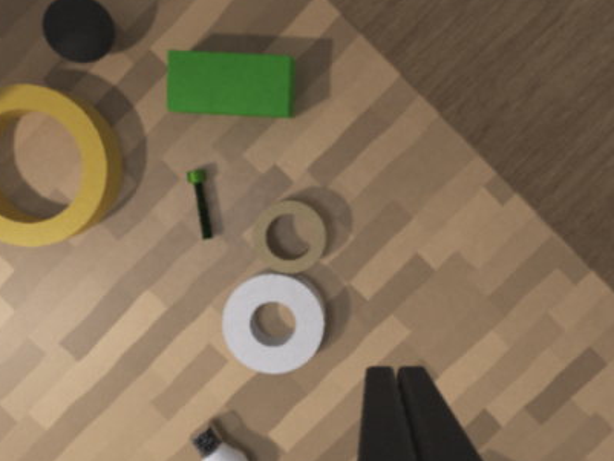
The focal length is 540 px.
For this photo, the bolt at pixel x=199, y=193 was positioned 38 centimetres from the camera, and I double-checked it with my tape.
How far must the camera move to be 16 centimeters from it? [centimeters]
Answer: 22 centimeters
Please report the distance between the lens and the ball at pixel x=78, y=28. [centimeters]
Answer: 33.8 centimeters
